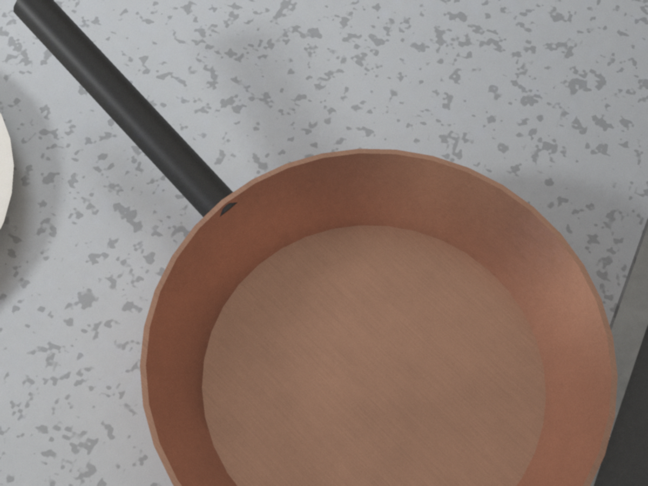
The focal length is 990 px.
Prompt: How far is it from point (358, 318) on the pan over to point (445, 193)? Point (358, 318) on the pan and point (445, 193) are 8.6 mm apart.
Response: It looks closer to 8.6 centimeters, so I'd double-check that 8.6 mm.

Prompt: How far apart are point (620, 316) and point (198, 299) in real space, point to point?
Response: 114.2 centimeters

